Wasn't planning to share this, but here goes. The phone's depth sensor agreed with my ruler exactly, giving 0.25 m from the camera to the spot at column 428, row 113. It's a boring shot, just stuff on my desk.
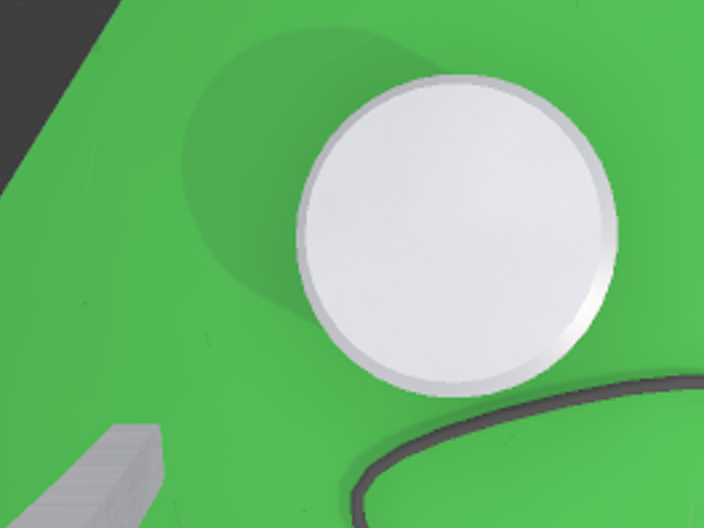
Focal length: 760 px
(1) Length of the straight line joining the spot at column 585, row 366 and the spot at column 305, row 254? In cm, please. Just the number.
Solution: 10.9
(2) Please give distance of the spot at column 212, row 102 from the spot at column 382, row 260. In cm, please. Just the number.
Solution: 12
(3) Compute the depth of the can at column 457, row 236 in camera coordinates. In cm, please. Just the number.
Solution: 24.4
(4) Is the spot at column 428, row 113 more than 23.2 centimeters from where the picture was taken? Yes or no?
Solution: yes
